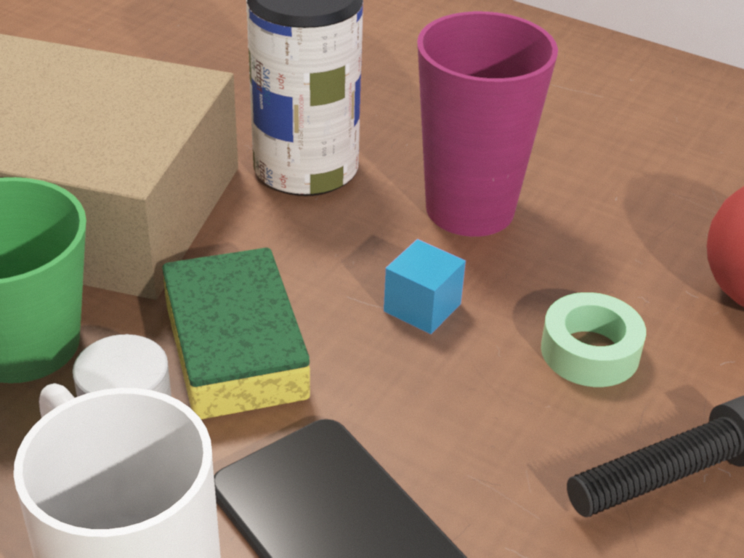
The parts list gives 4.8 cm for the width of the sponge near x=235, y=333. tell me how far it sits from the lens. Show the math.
True span = 4.8 cm, as given
Edges: (175, 342), (295, 320)
Apparent span = sqrt((295 - 175)^2 + (342 - 320)^2) = 122 px
Focal length: about 1180 px
Distance = focal length * true span / apparent span = 1180 * 4.8 / 122 = 46.4 cm
